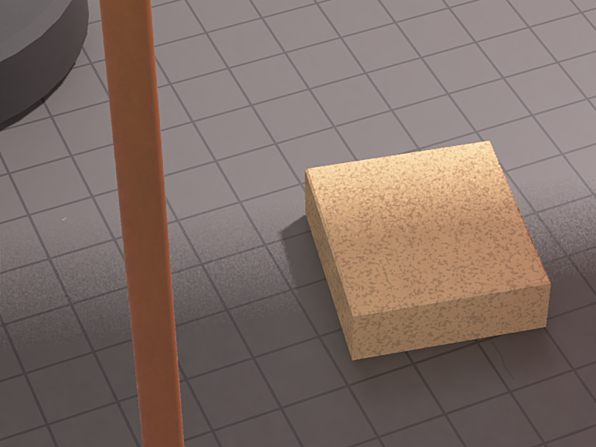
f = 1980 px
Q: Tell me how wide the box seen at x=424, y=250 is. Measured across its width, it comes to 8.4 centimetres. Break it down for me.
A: Physical size = 8.4 cm, as given
So the width is 8.4 cm.
